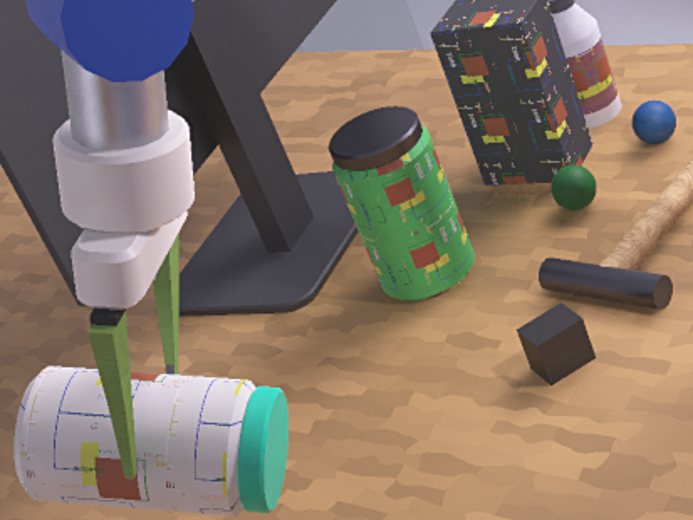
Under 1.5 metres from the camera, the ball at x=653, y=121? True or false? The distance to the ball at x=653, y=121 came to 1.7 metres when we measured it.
false

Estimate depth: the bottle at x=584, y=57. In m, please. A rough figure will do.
1.8

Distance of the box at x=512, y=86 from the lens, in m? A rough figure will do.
1.7

